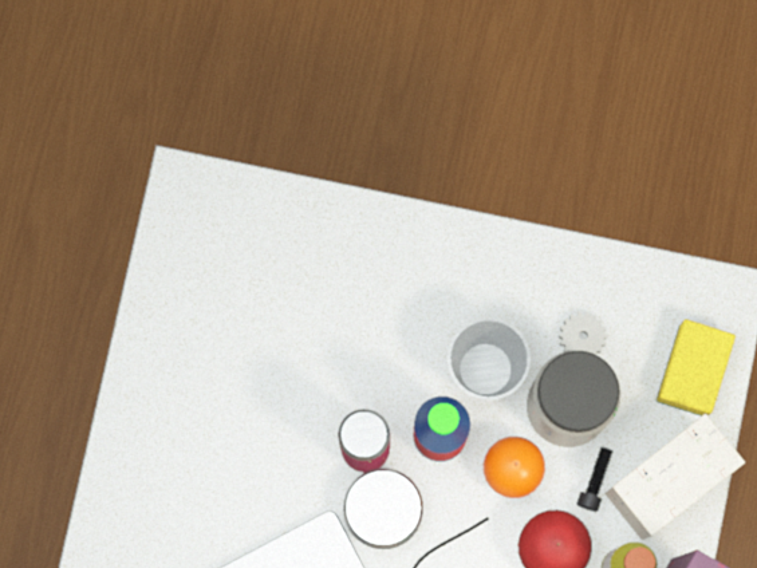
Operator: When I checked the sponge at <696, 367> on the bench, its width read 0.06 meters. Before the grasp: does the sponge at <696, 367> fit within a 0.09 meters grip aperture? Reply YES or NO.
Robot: YES
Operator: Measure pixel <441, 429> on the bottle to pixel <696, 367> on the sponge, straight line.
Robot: 0.31 meters
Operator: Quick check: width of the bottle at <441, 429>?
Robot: 0.06 meters
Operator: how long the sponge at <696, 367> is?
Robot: 0.09 meters
